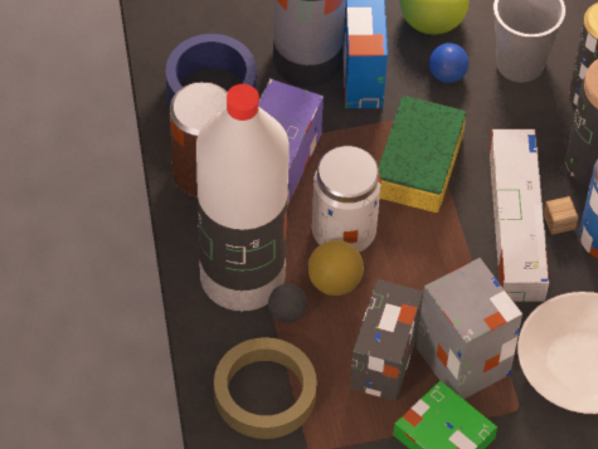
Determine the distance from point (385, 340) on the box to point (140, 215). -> 0.96m
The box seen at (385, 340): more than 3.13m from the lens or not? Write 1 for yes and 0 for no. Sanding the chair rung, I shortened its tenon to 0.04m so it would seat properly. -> 0
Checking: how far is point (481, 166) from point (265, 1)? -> 0.32m
